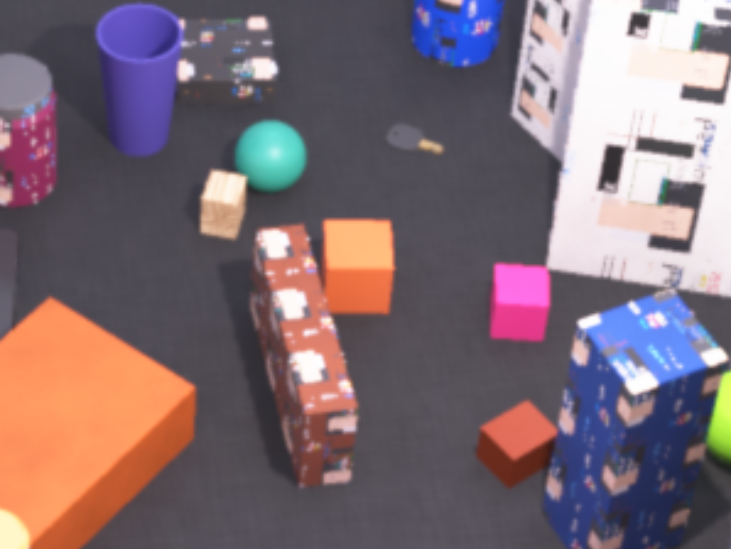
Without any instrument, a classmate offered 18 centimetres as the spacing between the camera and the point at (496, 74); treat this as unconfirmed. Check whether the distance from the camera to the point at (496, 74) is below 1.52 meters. no
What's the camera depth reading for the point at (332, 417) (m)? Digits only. 1.82
